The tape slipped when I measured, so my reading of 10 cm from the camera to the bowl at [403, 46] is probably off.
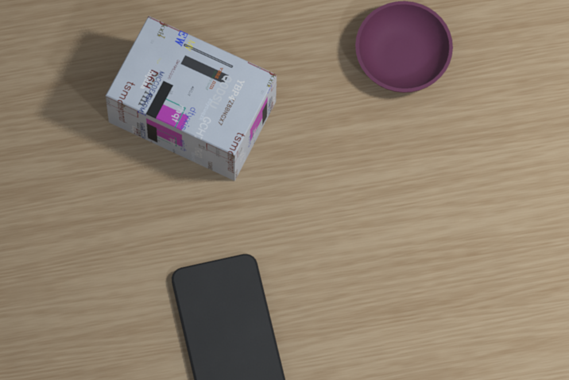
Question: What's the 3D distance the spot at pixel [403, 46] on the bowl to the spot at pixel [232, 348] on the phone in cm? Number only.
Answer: 30

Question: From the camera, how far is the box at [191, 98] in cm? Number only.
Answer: 248

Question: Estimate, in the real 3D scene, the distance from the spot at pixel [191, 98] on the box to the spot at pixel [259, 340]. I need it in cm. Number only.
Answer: 21

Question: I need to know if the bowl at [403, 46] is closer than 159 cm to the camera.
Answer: no

